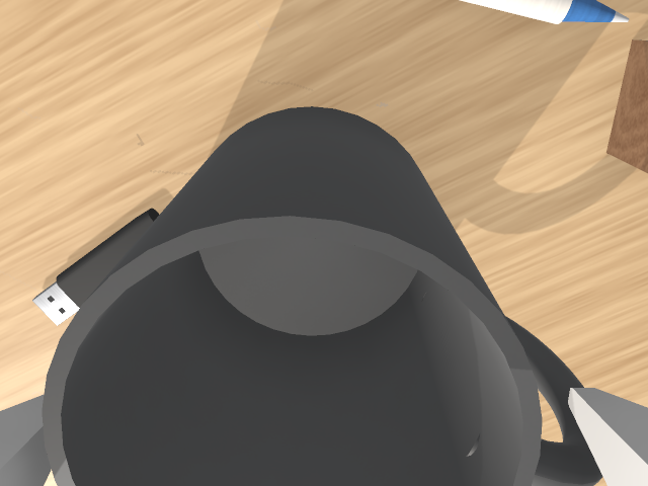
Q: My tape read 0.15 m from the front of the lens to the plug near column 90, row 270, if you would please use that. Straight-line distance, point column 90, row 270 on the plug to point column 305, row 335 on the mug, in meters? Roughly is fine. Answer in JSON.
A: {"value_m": 0.06}
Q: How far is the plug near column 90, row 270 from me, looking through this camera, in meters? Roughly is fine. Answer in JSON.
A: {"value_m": 0.15}
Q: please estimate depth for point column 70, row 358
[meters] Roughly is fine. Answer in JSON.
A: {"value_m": 0.07}
